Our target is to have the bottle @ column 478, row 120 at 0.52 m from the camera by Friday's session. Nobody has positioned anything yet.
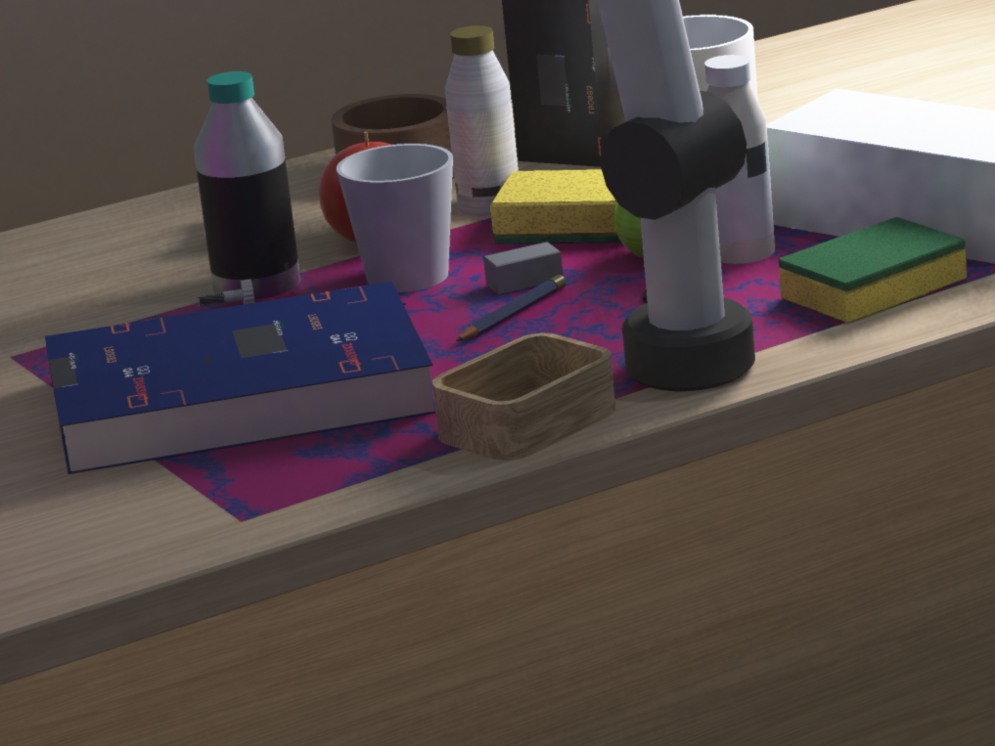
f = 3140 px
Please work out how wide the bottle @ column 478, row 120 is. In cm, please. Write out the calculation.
Distance from the camera ~ 222.3 cm
Opposite edges: (448, 124), (511, 118)
Apparent size = sqrt((511 - 448)**2 + (124 - 118)**2) = 63 px
Actual size = distance from the camera * apparent size / focal length = 222.3 * 63 / 3140 = 4.5 cm
